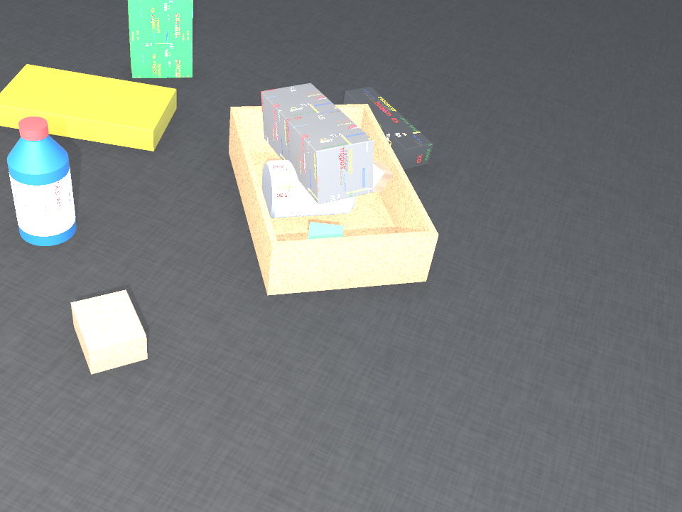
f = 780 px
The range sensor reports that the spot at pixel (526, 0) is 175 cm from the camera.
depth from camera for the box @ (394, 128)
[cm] The box @ (394, 128) has a depth from the camera of 118 cm.
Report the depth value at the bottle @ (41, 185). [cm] Relative to the camera, the bottle @ (41, 185) sits at a depth of 89 cm.
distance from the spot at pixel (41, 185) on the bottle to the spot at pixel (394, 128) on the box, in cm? The distance from the spot at pixel (41, 185) on the bottle to the spot at pixel (394, 128) on the box is 53 cm.
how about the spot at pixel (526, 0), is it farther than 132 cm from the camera yep
